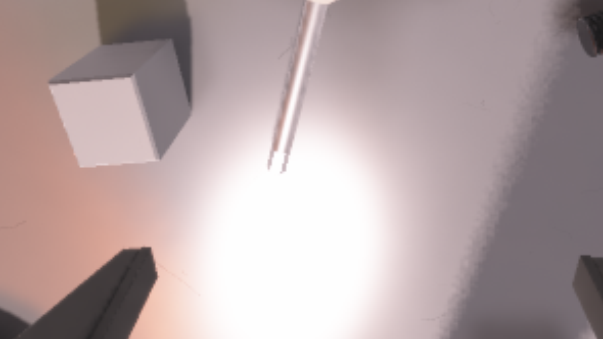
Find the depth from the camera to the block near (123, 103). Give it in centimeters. Roughly 15.7 centimetres from the viewpoint.
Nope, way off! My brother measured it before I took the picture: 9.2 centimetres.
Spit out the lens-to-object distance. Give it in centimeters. 9.2 centimetres.
